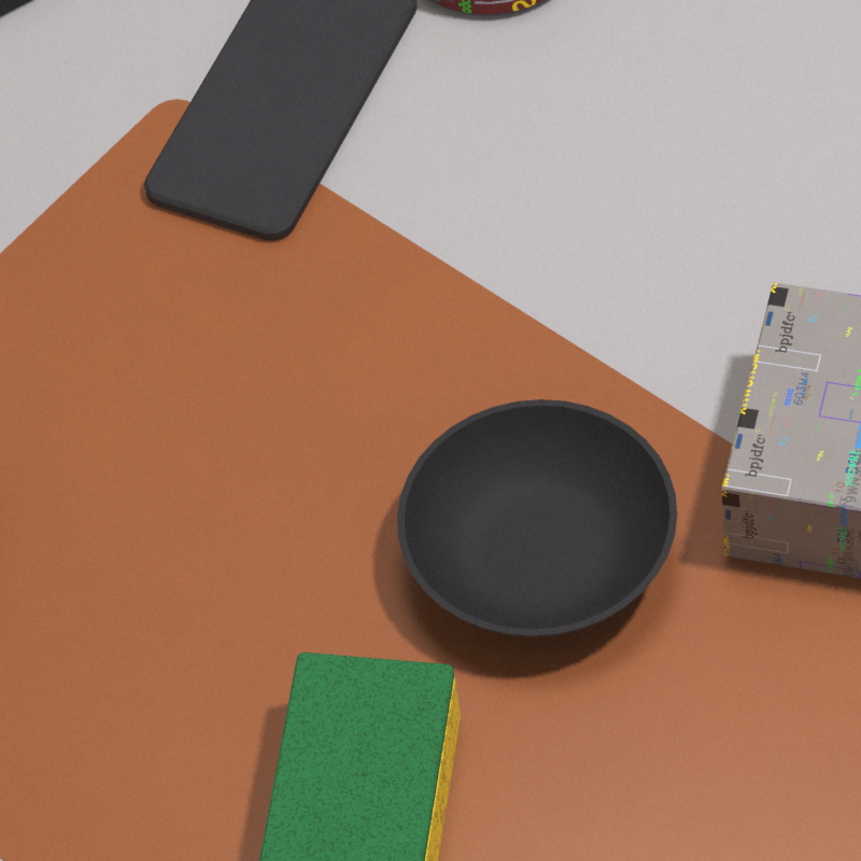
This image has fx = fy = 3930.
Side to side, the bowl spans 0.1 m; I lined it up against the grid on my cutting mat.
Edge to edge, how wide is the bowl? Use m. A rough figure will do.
0.1 m
